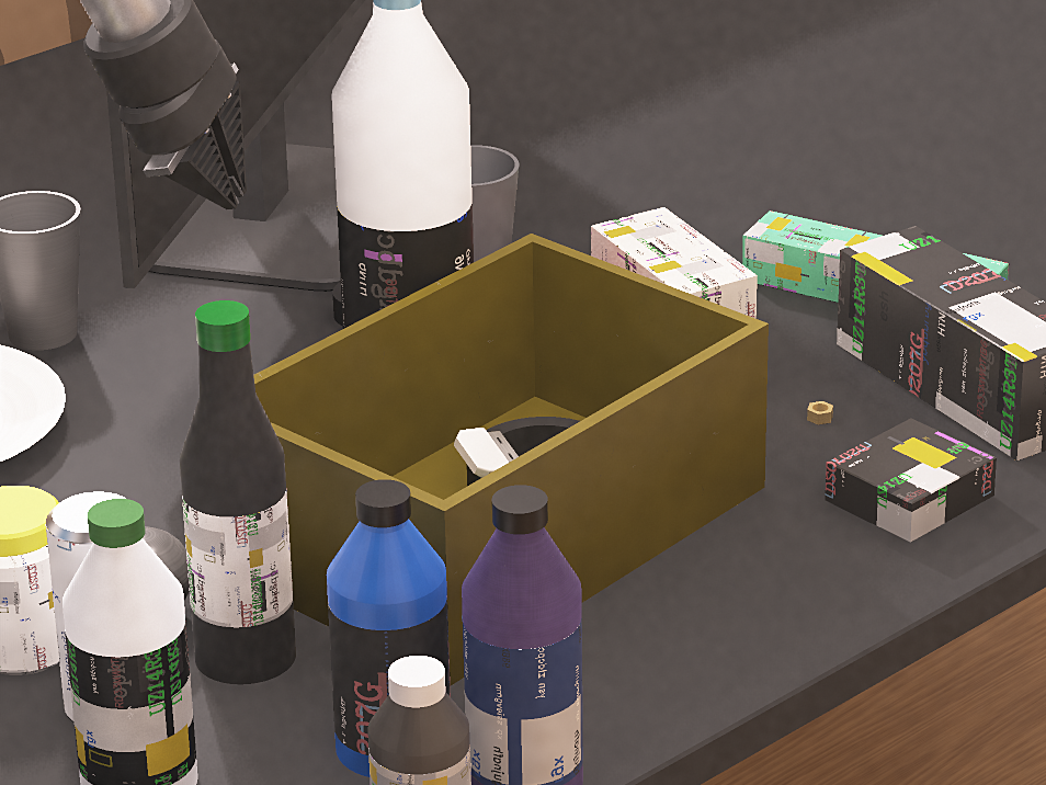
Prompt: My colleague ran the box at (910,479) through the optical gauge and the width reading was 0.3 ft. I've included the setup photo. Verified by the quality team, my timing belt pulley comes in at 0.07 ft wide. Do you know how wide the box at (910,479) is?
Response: 0.3 ft

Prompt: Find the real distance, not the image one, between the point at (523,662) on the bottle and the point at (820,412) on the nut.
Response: 1.7 ft

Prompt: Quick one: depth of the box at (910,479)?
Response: 7.3 ft

